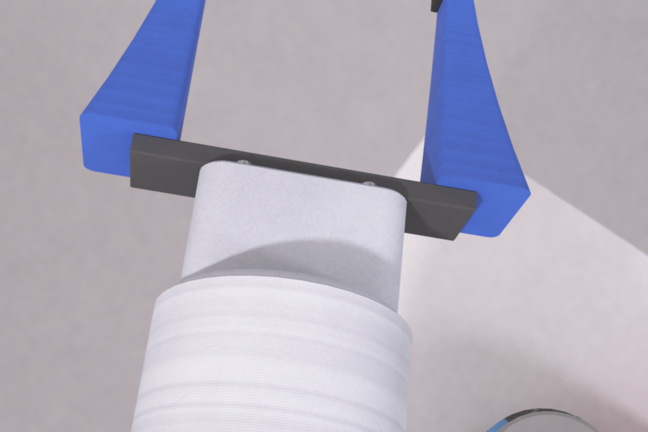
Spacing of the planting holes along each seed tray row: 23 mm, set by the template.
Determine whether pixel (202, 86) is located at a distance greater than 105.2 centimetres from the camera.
yes

